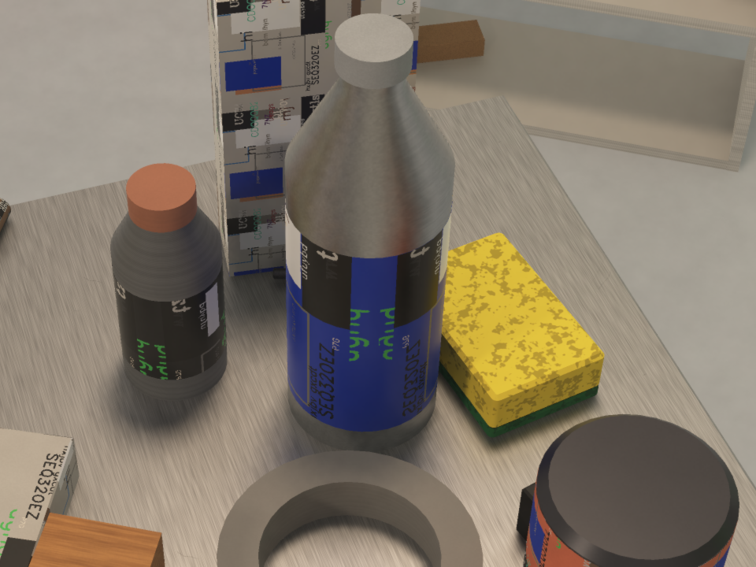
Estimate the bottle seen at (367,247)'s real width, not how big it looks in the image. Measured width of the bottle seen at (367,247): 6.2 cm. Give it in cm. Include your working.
Actual size = 6.2 cm, as given
Answer: 6.2 cm
